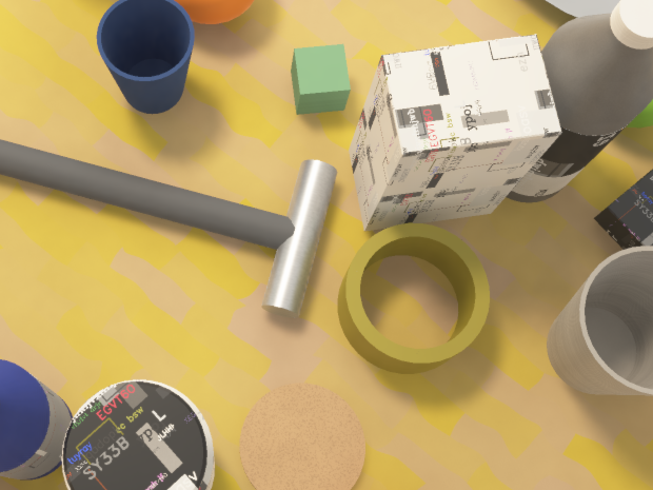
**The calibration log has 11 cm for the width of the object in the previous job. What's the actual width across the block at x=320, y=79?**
roughly 4.1 cm

